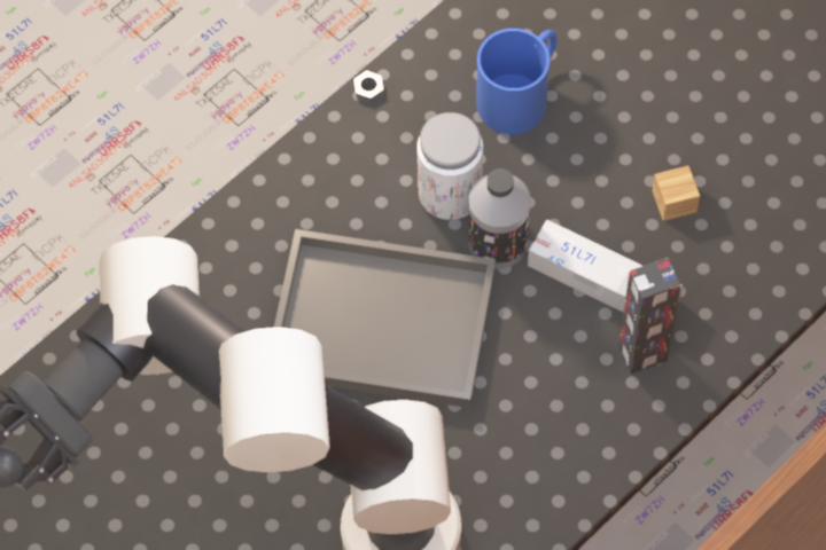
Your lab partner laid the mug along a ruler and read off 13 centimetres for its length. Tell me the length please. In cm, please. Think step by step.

Real size ≈ 13.0 cm (from the question)
Answer: 13.0 cm
